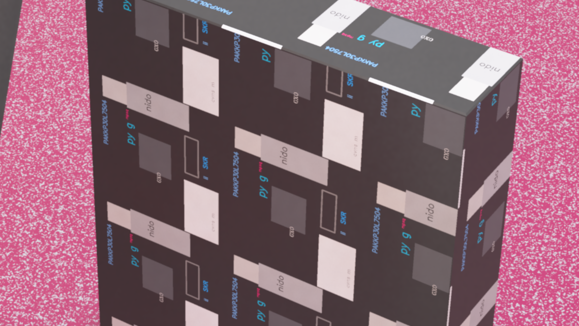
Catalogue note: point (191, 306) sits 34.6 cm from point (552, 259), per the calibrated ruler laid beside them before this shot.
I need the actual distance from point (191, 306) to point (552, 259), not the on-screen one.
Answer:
34.6 cm.
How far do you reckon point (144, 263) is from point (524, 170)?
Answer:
~42.4 cm.
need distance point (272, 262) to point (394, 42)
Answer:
~16.3 cm.
